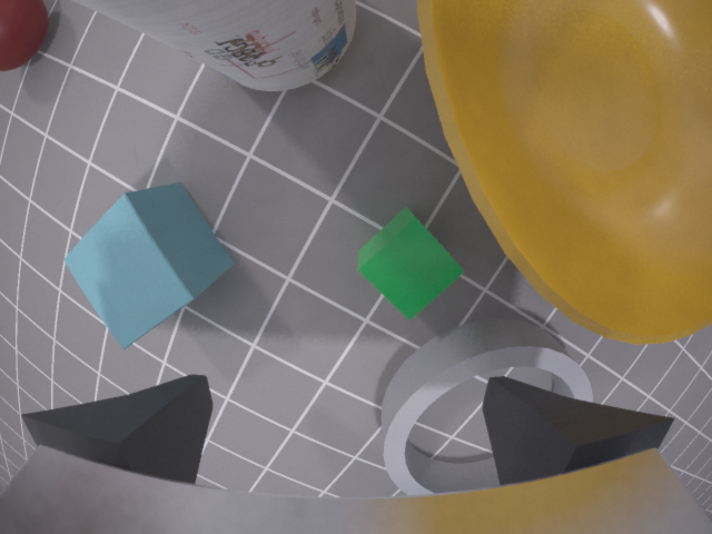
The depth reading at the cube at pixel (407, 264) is 11 centimetres.
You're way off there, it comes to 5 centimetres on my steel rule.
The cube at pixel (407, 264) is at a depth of 5 centimetres.
